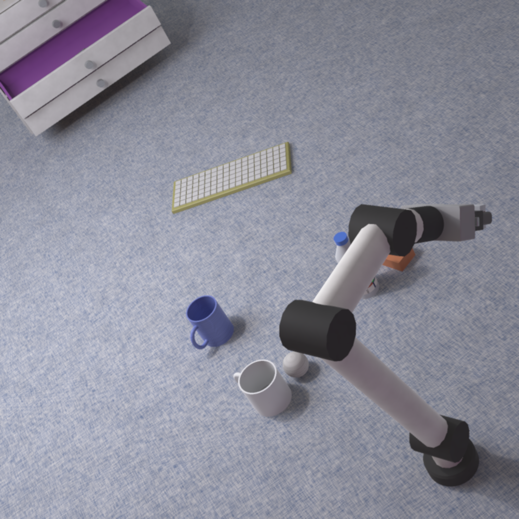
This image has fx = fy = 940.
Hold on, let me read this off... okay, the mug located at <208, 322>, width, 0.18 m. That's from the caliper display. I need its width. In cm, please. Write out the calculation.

Real span = 18.0 cm (your figure)
No estimate is needed, so the answer is 18.0 cm.
